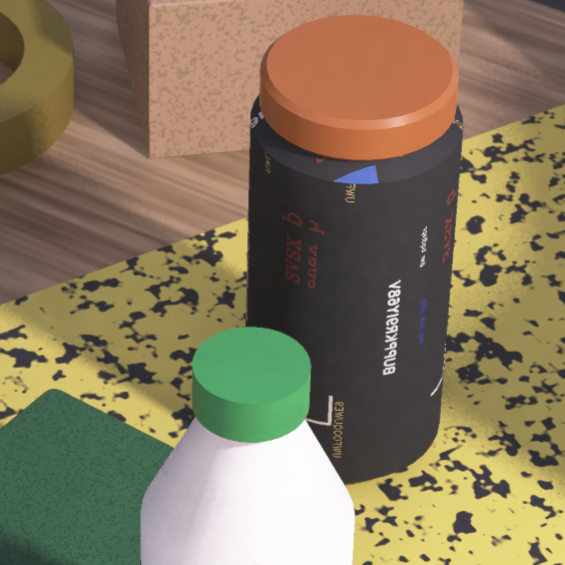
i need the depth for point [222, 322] Around 1.007 m.
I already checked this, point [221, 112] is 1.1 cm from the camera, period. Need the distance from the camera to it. 1.1 cm can't be right. It looks like about 1.075 m.
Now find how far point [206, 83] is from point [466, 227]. Around 0.11 m.
